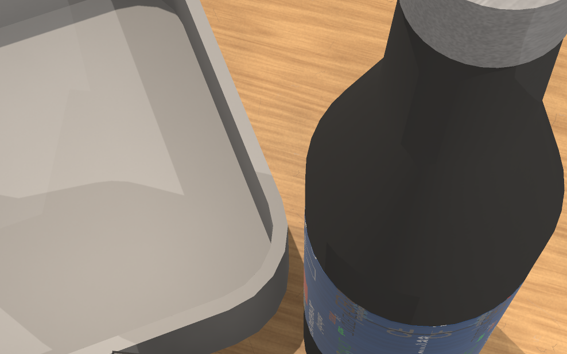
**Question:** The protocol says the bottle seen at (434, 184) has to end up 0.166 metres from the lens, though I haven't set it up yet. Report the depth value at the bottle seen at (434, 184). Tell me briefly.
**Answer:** I'd say 0.208 metres.

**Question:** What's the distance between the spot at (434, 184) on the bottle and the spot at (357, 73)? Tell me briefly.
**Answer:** Estimated: 0.21 metres.

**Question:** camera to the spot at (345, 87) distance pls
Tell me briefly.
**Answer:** 0.411 metres.

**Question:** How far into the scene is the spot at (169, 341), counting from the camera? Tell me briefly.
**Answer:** Somewhere near 0.339 metres.

